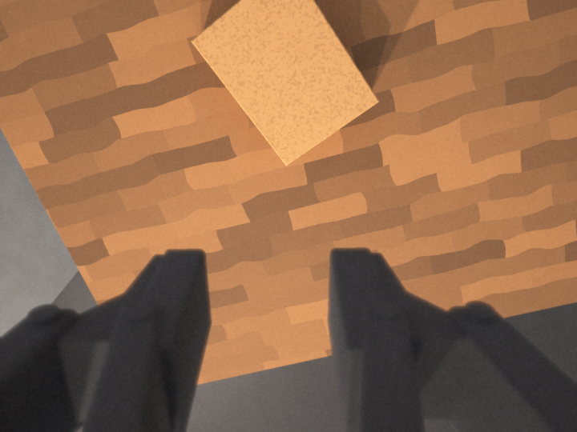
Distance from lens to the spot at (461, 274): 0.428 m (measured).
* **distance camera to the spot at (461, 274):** 0.428 m
